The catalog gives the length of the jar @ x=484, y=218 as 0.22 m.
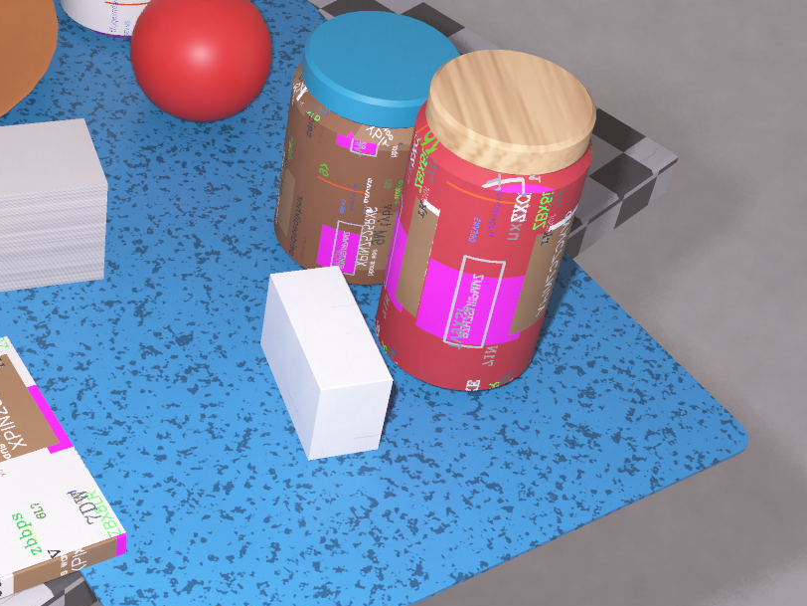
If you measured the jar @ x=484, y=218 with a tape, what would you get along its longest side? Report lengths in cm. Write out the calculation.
Real span: about 22.0 cm (as stated)
Answer: 22.0 cm
